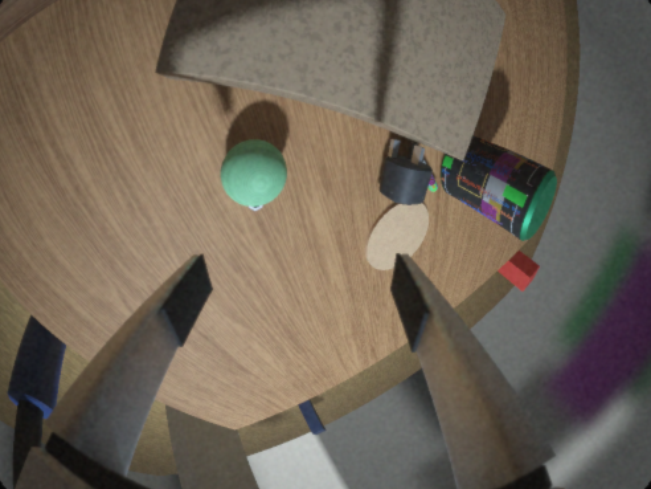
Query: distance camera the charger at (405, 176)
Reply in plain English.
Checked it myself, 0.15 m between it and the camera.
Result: The camera sees the charger at (405, 176) at a depth of 0.15 m.
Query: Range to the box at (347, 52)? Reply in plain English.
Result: Along the camera's viewing axis, the box at (347, 52) is 0.078 m out.
